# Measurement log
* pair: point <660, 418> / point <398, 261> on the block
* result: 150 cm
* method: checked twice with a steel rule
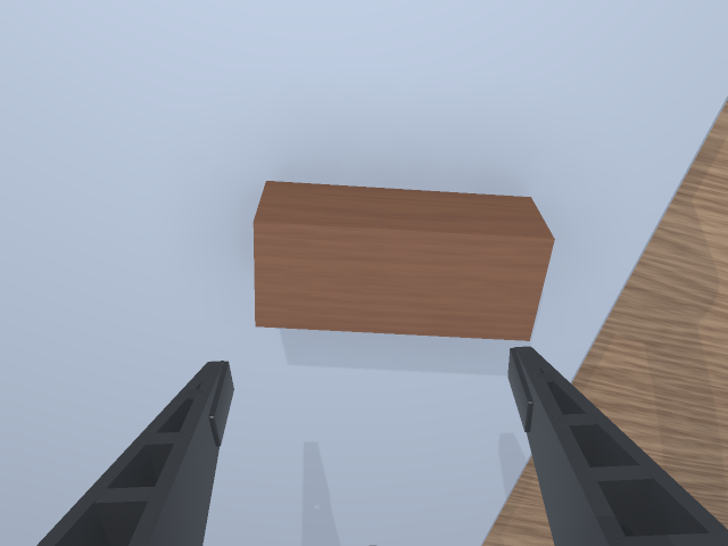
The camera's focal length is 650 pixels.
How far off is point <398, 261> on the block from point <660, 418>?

150 cm

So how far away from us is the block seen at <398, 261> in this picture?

24.4 cm

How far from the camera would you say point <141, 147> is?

26 cm

